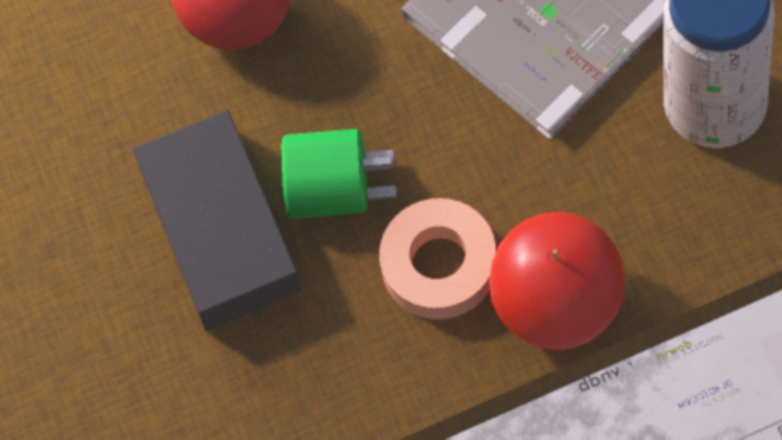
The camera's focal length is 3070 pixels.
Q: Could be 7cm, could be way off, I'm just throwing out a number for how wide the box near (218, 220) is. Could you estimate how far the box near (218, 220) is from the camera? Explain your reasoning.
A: Actual size ≈ 5.8 cm
Edge pixels: (168, 240), (265, 200)
Size in pixels = √((265 − 168)² + (240 − 200)²) = 105 px
Depth = focal length × actual size ÷ size in pixels = 3070 × 5.8 ÷ 105 = 169.6 cm
